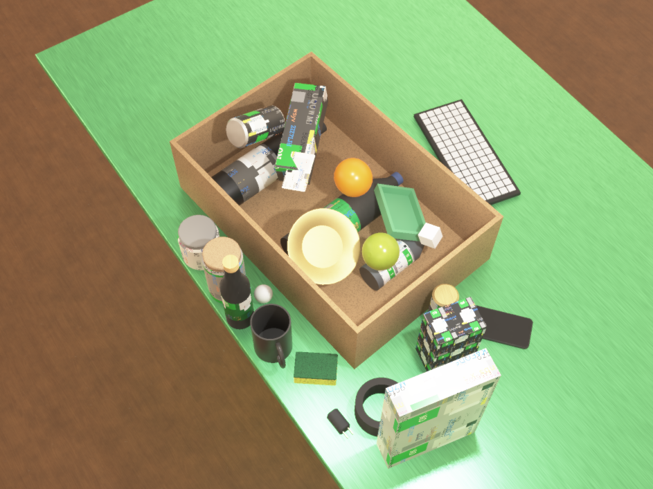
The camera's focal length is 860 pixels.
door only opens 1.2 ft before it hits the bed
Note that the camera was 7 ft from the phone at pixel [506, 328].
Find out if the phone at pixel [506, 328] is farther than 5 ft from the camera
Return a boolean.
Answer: true
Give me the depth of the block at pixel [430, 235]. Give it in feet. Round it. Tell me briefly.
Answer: The camera is separated from the block at pixel [430, 235] by 7 ft.
